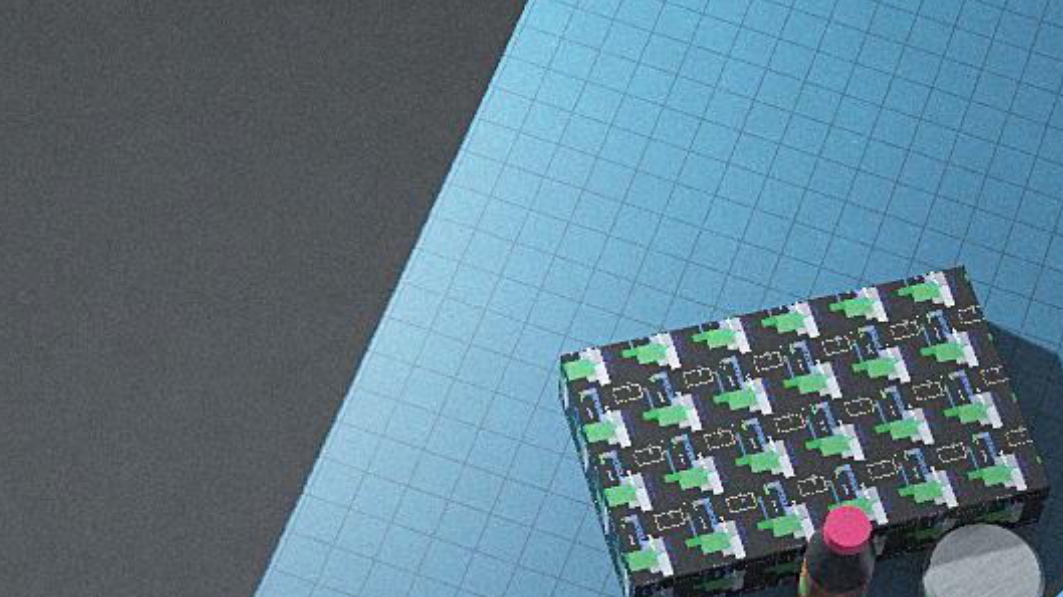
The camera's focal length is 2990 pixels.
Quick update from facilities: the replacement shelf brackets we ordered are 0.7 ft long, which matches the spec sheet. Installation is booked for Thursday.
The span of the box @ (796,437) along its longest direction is 1 ft.
